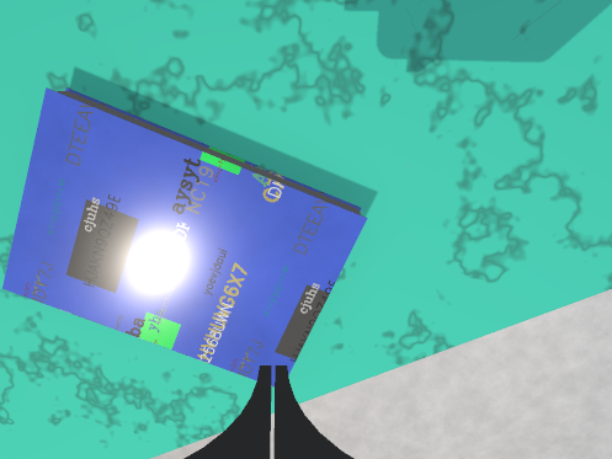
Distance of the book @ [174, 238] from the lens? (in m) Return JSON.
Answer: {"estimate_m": 0.281}
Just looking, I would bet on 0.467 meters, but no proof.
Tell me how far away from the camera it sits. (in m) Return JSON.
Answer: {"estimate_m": 0.281}
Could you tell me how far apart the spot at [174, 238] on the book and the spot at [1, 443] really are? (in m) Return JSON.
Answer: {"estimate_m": 0.268}
